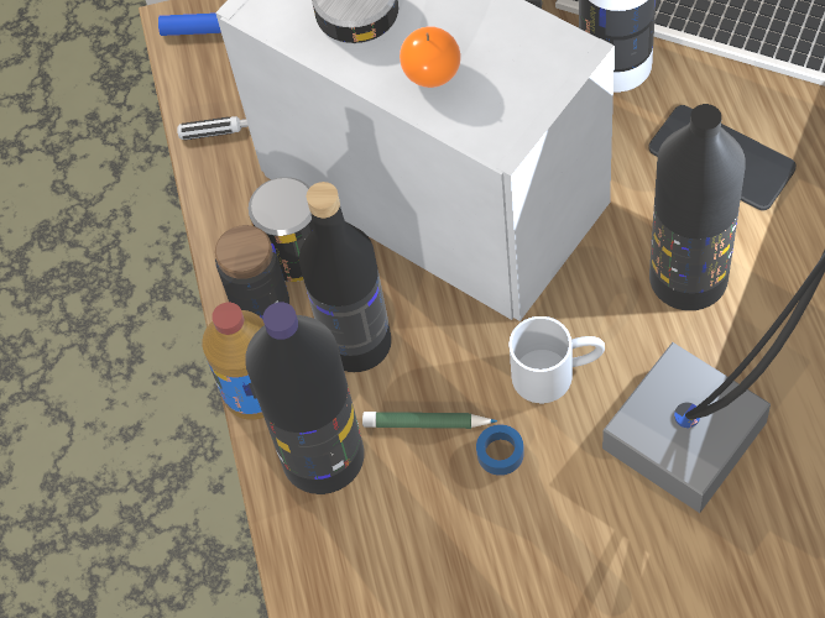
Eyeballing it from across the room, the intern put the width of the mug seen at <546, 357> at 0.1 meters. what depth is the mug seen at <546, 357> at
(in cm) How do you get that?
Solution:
Physical span ≈ 7.9 cm
Endpoints: (516, 326), (570, 377)
Span in the image = √((570 - 516)² + (377 - 326)²) = 74 px
Focal length ≈ 1750 px
Distance = focal length · physical span / span in the image = 1750 · 7.9 / 74 = 186.8 cm
